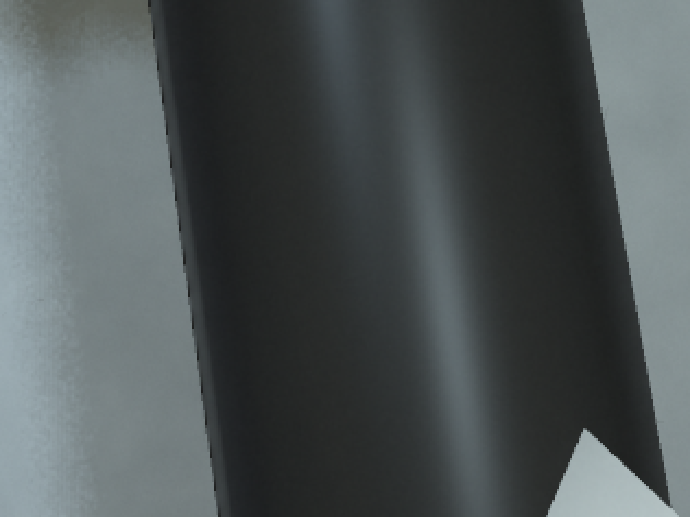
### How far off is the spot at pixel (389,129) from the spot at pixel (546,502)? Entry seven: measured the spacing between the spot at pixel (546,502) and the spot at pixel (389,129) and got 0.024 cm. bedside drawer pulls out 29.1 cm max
About 4.9 cm, going by the photo. Is 0.024 cm a typo?

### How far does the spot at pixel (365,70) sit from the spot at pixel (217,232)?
3 cm

